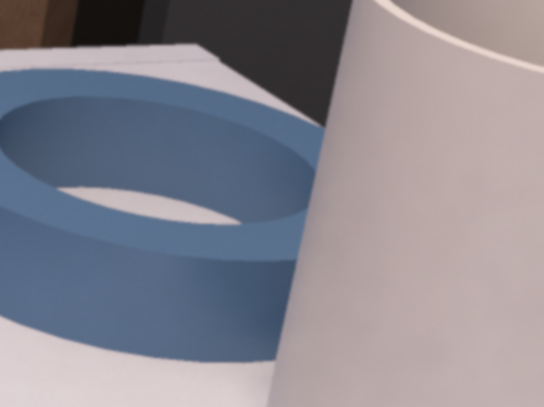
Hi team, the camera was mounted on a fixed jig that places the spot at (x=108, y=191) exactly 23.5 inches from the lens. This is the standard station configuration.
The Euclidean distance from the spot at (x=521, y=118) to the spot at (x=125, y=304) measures 5.3 inches.
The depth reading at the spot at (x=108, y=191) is 23.5 inches.
